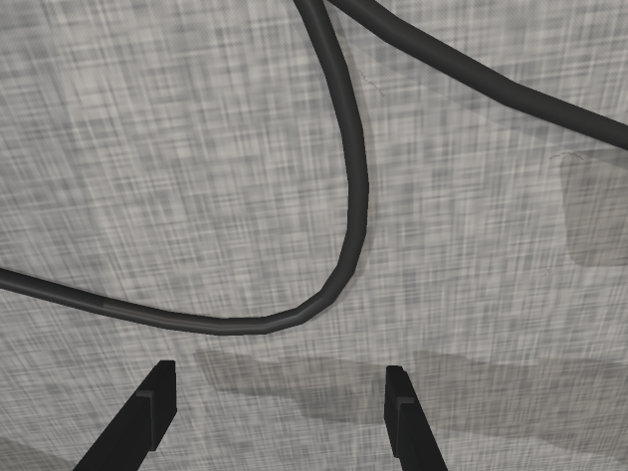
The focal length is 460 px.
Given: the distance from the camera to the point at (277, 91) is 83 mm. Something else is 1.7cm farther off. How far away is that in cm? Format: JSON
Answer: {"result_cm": 10}
